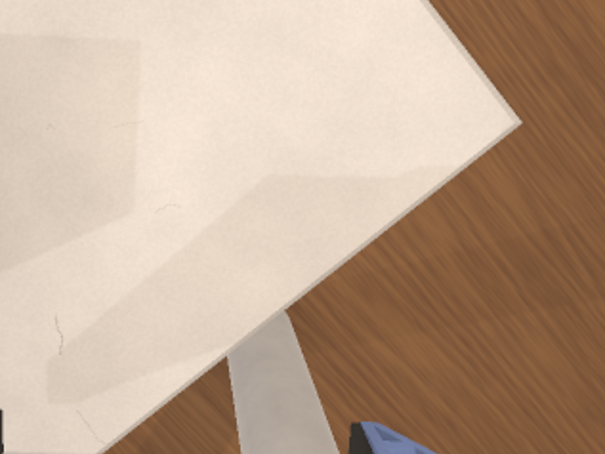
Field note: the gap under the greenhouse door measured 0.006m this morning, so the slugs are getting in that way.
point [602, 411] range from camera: 1.058m
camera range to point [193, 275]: 0.161m
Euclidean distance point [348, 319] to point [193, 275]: 0.807m
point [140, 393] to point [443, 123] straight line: 0.095m
